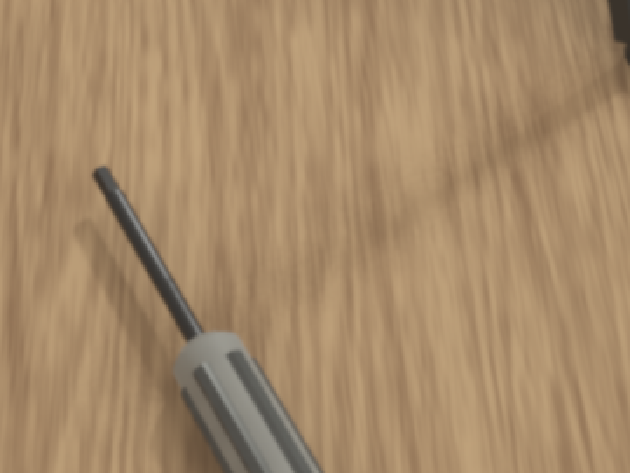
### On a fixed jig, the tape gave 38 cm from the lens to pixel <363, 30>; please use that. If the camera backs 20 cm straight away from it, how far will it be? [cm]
58 cm

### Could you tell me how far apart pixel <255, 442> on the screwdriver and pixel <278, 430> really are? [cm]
0.5 cm

